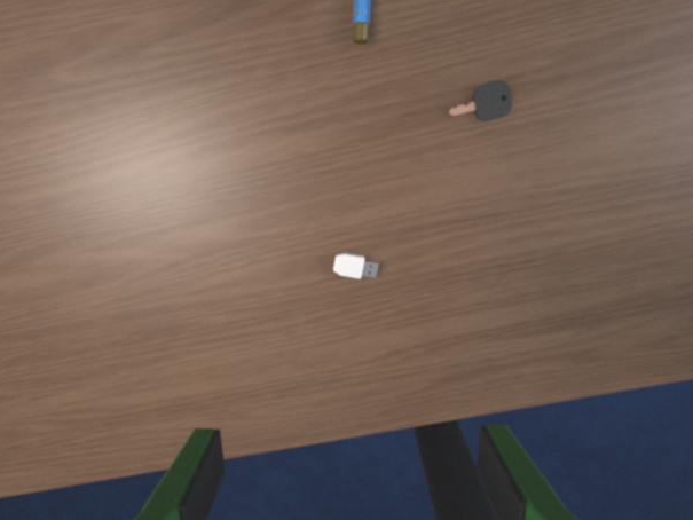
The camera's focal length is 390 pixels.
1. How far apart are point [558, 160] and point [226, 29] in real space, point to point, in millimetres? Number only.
260
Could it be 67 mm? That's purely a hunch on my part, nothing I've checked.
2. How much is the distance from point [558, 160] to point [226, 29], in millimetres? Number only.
260
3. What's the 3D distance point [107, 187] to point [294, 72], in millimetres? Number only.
170
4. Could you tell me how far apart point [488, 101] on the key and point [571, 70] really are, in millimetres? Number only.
61
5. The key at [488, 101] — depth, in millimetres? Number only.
285
